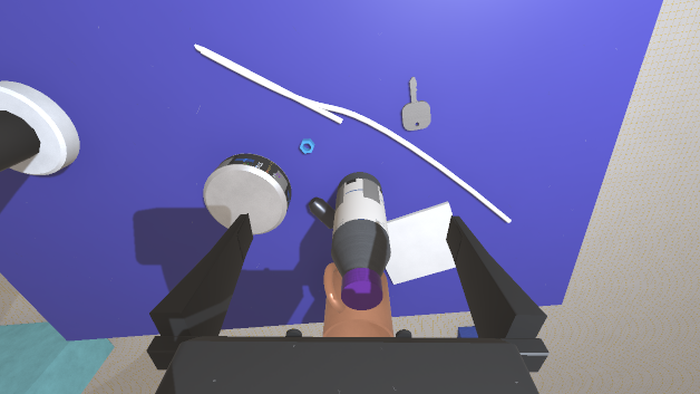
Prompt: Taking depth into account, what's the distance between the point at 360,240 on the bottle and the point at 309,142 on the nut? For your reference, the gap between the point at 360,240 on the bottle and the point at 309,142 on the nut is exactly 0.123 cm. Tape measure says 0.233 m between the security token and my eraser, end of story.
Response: That 0.123 cm doesn't fit this picture. I'd estimate 0.123 m.

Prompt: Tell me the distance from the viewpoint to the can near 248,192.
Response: 0.307 m

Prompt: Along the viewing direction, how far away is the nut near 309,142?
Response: 0.309 m

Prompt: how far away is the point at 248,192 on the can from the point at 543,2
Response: 0.307 m

